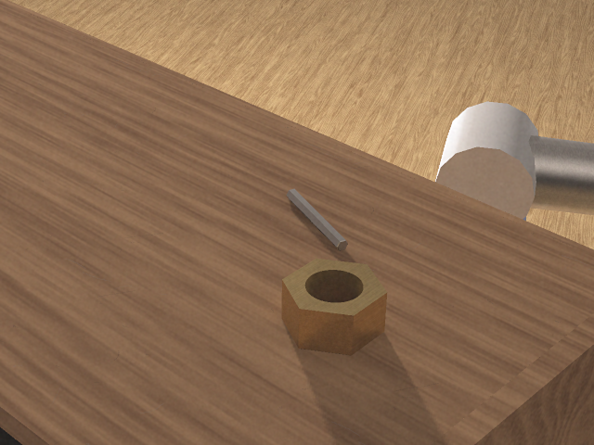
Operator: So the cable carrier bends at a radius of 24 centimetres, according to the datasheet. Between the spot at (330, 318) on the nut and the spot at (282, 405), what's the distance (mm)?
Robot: A string stretched from the spot at (330, 318) on the nut to the spot at (282, 405) would measure 35 mm.
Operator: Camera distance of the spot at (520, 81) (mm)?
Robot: The spot at (520, 81) is at a depth of 3756 mm.
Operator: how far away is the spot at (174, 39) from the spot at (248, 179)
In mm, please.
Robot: Straight-line distance, the spot at (248, 179) to the spot at (174, 39): 3580 mm.
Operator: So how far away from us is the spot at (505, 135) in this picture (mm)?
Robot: Relative to the camera, the spot at (505, 135) sits at a depth of 892 mm.
